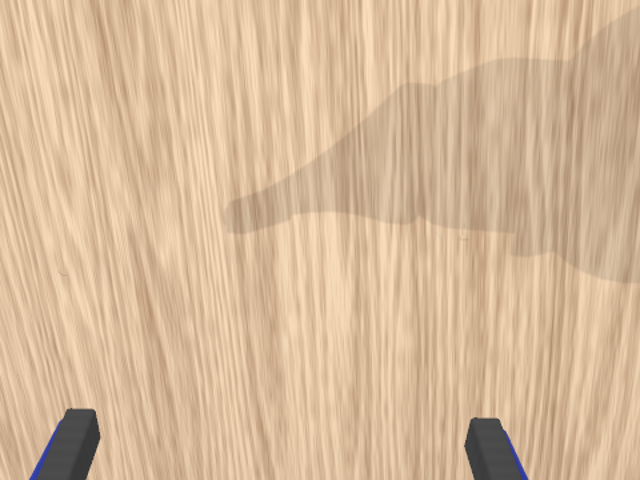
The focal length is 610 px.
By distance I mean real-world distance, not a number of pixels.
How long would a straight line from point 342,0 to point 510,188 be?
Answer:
0.07 m
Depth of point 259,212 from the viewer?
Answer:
0.181 m
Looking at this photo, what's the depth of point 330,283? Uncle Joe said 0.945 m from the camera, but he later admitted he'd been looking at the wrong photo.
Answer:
0.187 m
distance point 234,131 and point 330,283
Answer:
0.054 m
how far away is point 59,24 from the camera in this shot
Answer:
0.166 m
